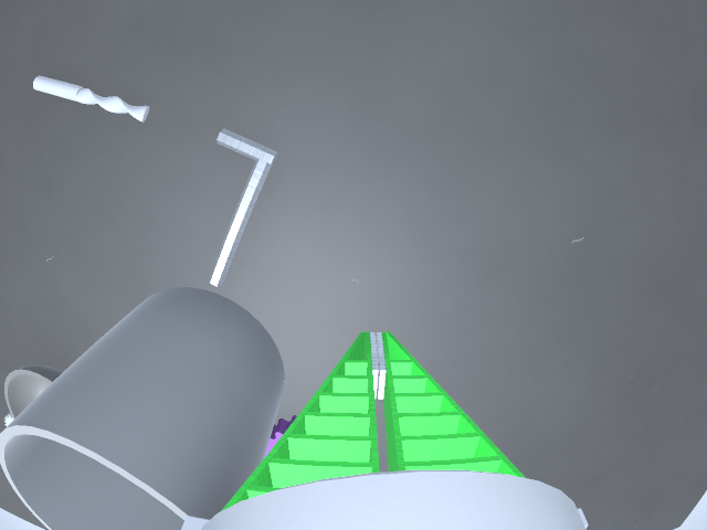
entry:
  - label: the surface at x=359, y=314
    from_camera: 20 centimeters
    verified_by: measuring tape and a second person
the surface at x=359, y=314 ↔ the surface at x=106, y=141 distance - 17 centimeters
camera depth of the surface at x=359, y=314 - 20 centimeters
